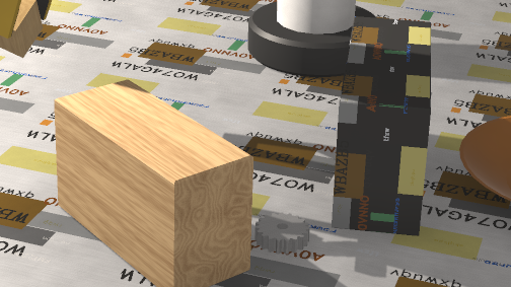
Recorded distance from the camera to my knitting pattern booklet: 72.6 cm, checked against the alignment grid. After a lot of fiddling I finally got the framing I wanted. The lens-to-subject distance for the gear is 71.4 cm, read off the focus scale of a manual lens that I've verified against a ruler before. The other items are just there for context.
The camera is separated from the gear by 71.4 cm.
